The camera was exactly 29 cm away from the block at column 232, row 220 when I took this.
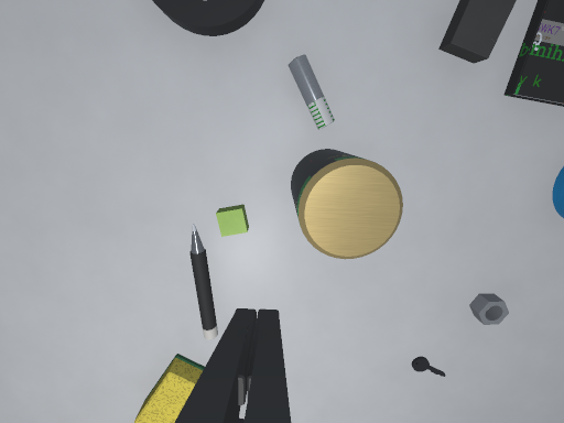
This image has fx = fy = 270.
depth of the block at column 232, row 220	29 cm
